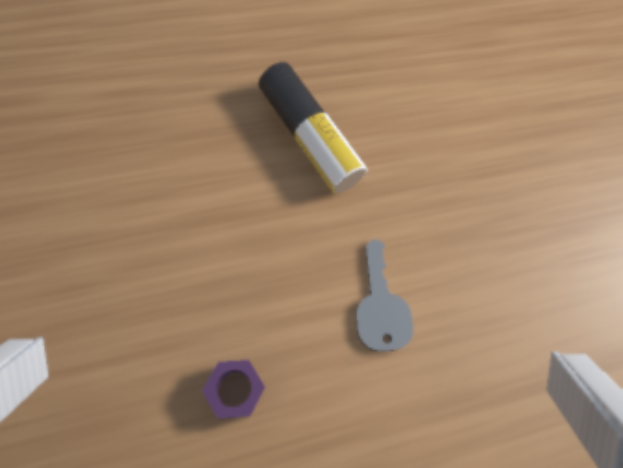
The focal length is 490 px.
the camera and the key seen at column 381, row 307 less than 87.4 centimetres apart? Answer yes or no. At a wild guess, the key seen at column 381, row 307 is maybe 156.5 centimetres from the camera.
yes
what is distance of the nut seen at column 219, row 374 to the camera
approximately 18 centimetres
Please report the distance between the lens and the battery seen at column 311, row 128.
approximately 21.3 centimetres
